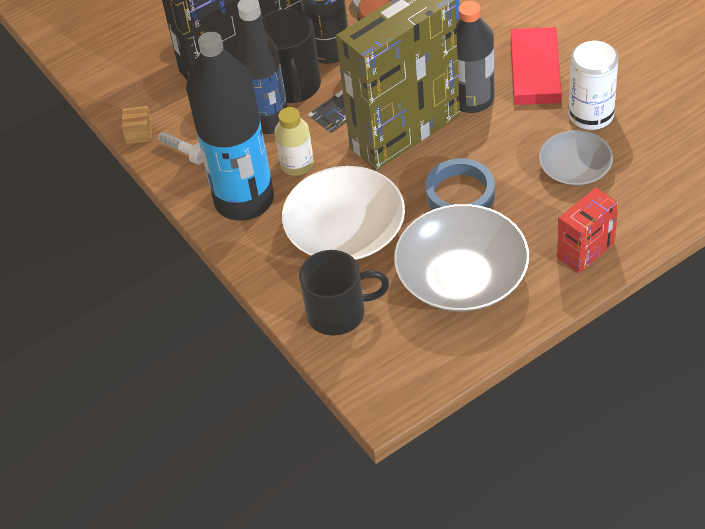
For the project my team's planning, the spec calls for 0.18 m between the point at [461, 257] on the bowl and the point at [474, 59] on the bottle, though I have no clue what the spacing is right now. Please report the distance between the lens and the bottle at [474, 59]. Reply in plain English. The z-distance from the camera to the bottle at [474, 59] is 2.15 m.
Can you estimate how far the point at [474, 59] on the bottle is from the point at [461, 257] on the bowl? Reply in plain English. Going straight from the point at [461, 257] on the bowl to the point at [474, 59] on the bottle covers 0.29 m.
